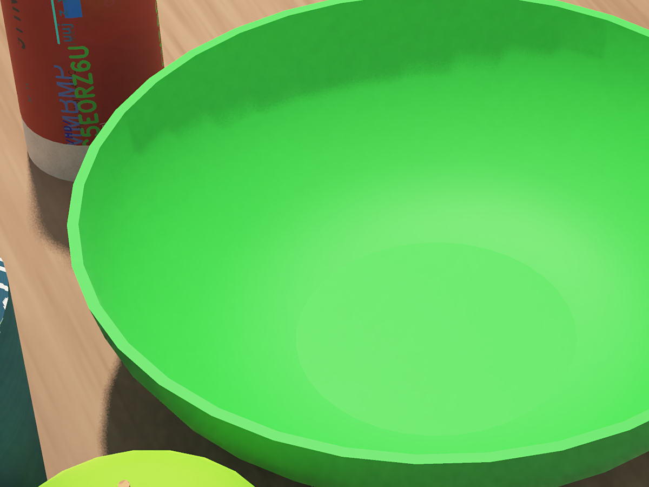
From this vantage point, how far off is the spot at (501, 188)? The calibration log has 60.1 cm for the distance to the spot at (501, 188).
60.1 cm
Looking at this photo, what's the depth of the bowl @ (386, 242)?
approx. 59.3 cm
